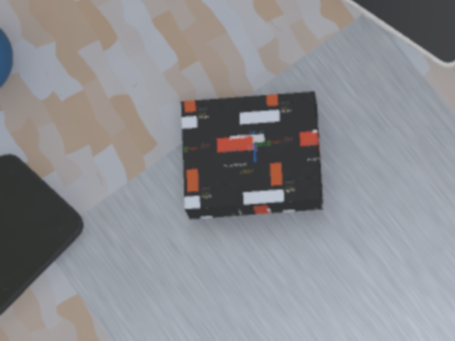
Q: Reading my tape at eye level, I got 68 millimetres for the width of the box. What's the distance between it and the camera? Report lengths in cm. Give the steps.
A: Physical size ~ 6.8 cm, as given
Opposite edges: (183, 160), (319, 150)
Apparent size = sqrt((319 - 183)**2 + (160 - 150)**2) = 136 px
Focal length ~ 1810 px
Depth = focal length * physical size / apparent size = 1810 * 6.8 / 136 = 90.5 cm
